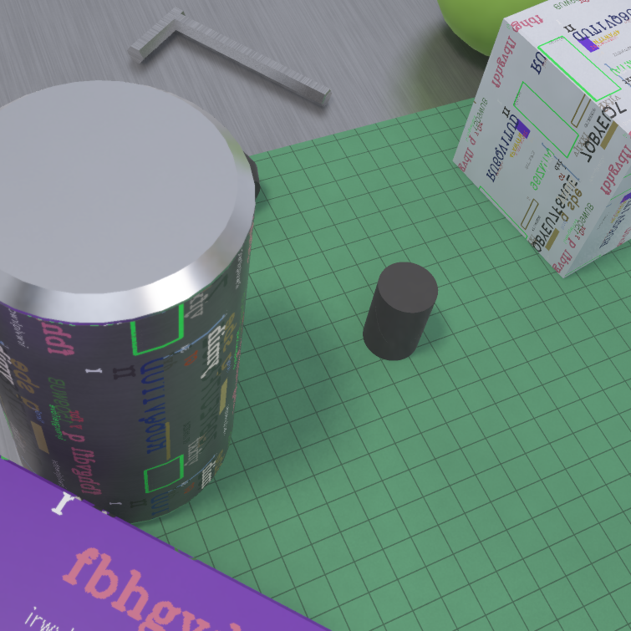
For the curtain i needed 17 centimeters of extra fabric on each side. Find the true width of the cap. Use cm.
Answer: 1.9
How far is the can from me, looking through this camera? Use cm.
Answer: 17.8
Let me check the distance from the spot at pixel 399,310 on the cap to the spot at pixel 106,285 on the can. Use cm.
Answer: 13.2
